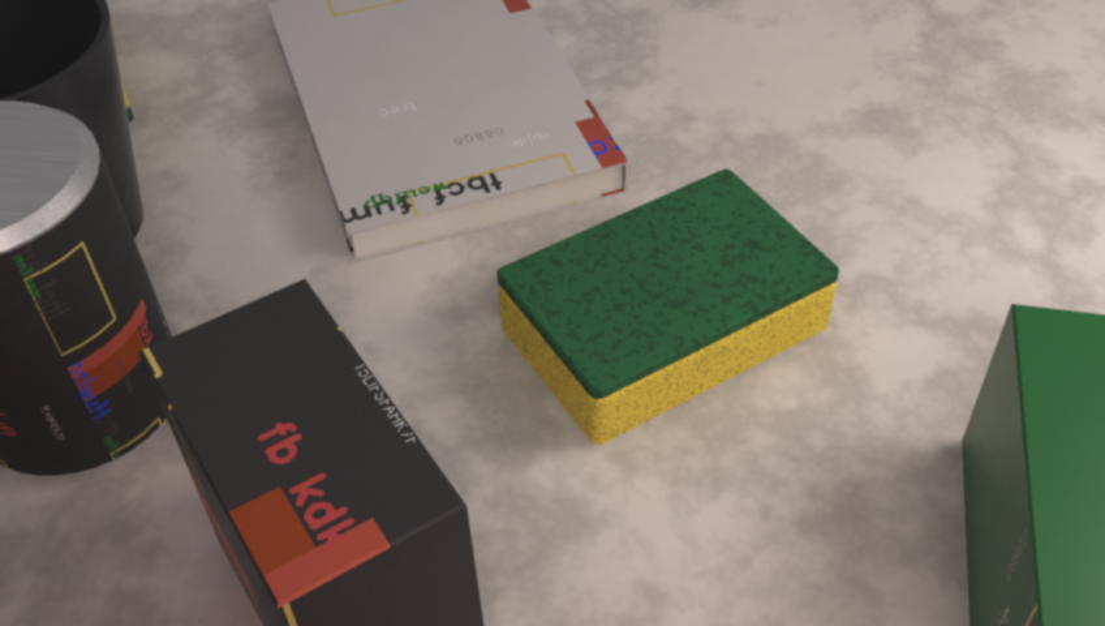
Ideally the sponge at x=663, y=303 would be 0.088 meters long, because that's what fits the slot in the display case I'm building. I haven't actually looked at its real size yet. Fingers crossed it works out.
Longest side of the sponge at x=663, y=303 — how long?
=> 0.11 meters or so.
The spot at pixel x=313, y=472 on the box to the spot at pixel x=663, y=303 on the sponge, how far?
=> Straight line: 0.164 meters.
